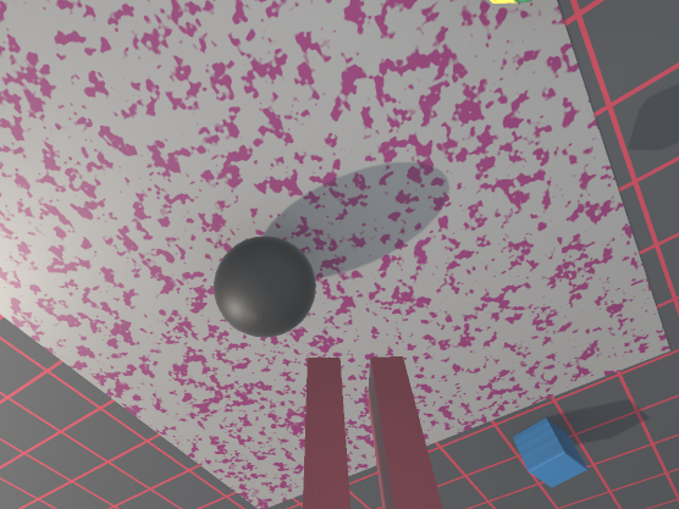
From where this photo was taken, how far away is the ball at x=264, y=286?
The ball at x=264, y=286 has a depth from the camera of 14.7 cm.
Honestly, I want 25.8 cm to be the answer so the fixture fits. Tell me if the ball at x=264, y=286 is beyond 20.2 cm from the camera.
No.
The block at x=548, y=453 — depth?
The distance between the lens and the block at x=548, y=453 is 22.6 cm.
